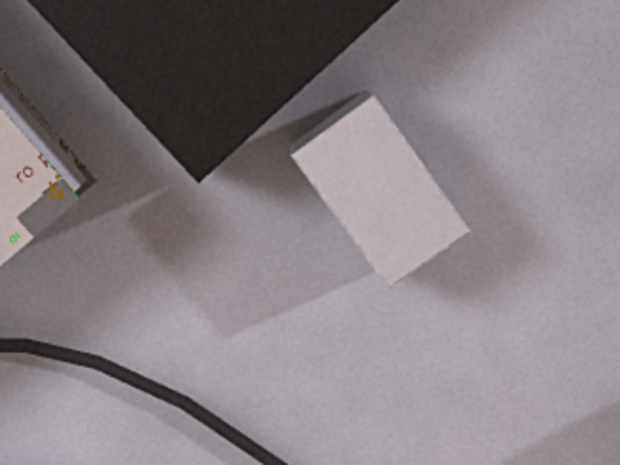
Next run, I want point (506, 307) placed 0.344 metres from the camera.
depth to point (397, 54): 0.267 metres.
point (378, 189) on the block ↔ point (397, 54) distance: 0.037 metres.
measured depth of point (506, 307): 0.282 metres.
